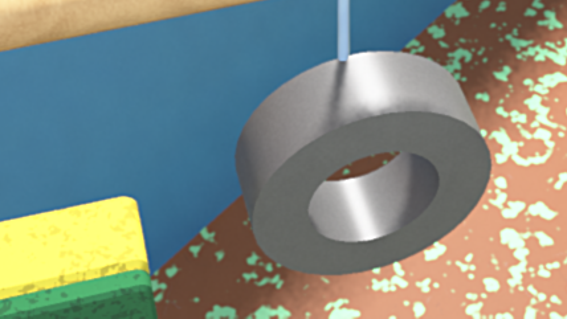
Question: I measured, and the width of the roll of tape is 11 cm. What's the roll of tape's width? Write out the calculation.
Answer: Physical size ≈ 11.0 cm (your figure)
Answer: 11.0 cm
